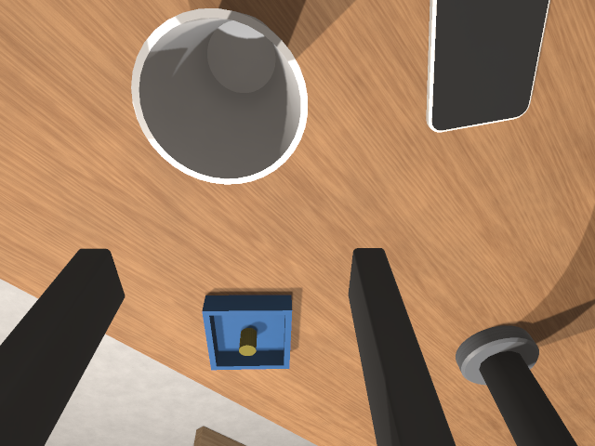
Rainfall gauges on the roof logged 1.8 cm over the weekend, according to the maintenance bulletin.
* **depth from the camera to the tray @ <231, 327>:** 39.3 cm
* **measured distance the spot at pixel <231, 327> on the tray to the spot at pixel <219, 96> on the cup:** 25.1 cm
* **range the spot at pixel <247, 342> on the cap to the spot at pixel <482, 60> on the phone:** 32.2 cm
